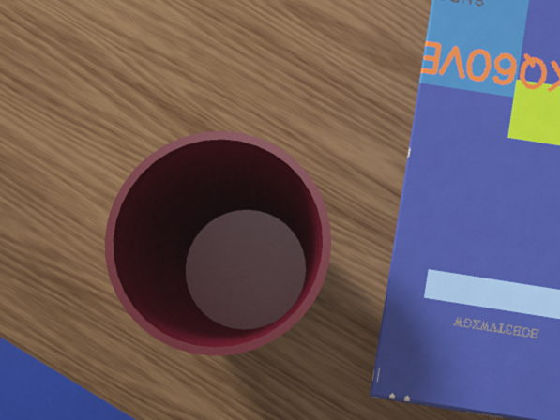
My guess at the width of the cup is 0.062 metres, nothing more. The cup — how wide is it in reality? 0.079 metres
